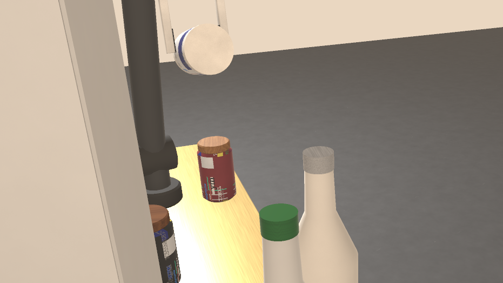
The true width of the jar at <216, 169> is 6.5 centimeters.
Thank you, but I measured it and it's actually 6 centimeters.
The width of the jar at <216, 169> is 6 centimeters.
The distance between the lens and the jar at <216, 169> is 102.1 centimeters.
